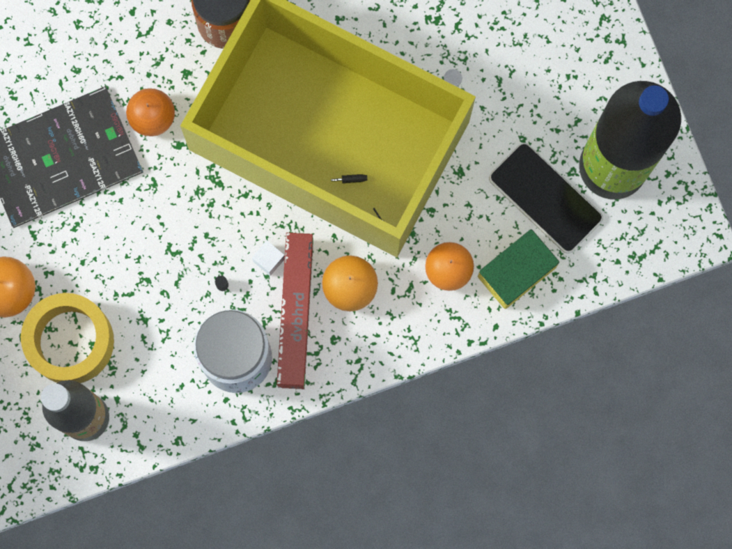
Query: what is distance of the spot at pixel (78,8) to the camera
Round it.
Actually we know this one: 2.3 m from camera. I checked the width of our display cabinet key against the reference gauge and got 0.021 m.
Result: 2.3 m
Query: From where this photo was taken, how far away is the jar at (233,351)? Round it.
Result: about 2.1 m
